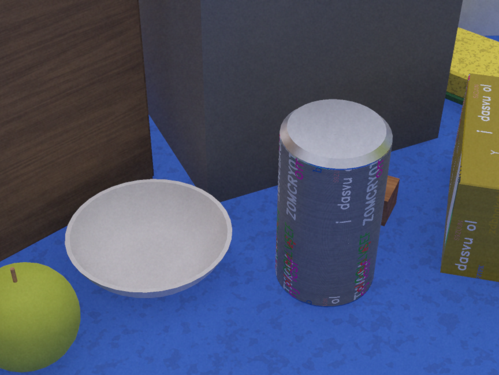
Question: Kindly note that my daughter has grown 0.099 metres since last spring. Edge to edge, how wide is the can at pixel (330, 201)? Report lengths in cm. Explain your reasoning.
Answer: Depth ≈ 54.1 cm
Opposite edges: (277, 201), (382, 205)
Apparent span = √((382 - 277)² + (205 - 201)²) = 105 px
Focal length ≈ 900 px
Actual span = depth × apparent span / focal length = 54.1 × 105 / 900 = 6.3 cm
